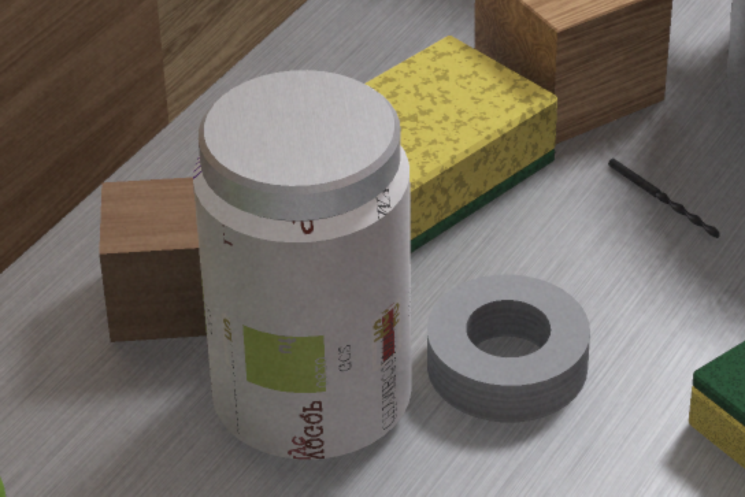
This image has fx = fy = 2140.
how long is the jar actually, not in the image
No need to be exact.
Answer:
6in
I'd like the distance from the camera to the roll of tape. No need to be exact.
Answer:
31in
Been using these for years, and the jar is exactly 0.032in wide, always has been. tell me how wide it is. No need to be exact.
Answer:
0.032in can't be right. It looks like about 3in.
